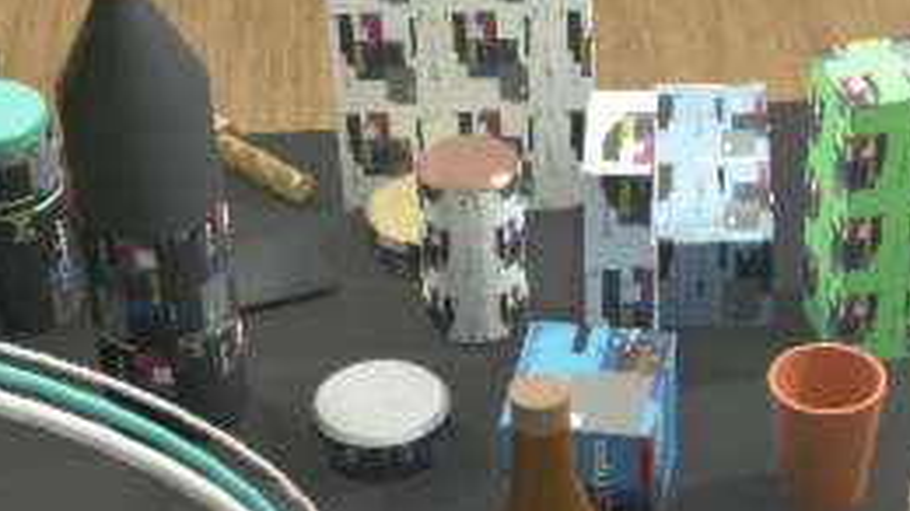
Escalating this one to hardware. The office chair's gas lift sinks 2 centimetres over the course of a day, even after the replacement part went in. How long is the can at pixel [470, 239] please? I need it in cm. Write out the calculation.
Distance ~ 171.8 cm
Endpoints: (465, 134), (478, 344)
Span in the image = sqrt((478 - 465)**2 + (344 - 134)**2) = 210 px
Focal length ~ 2720 px
Physical span = distance * span in the image / focal length = 171.8 * 210 / 2720 = 13.3 cm
